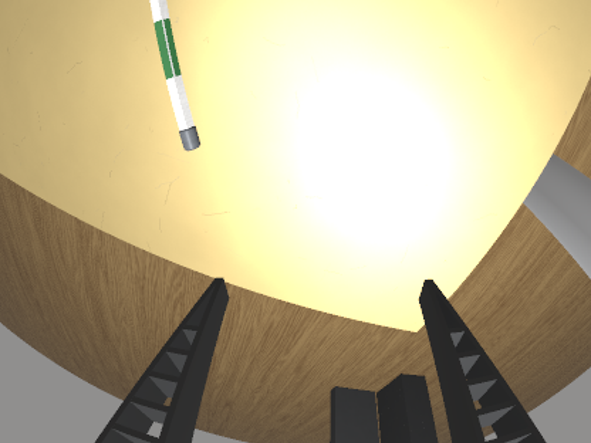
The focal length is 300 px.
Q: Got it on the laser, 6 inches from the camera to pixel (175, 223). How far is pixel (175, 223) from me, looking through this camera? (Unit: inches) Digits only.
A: 6
